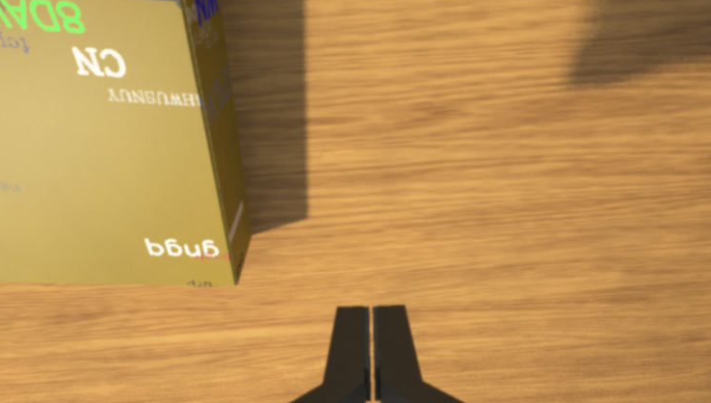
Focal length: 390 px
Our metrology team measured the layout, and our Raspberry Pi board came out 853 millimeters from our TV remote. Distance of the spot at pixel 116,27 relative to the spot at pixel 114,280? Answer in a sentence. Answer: Measured in 3D, the distance from the spot at pixel 114,280 to the spot at pixel 116,27 is 109 millimeters.
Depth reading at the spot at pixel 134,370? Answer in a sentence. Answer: In camera coordinates, the spot at pixel 134,370 has a depth of 278 millimeters.
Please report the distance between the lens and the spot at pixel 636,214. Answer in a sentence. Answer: The range from the camera to the spot at pixel 636,214 is 196 millimeters.
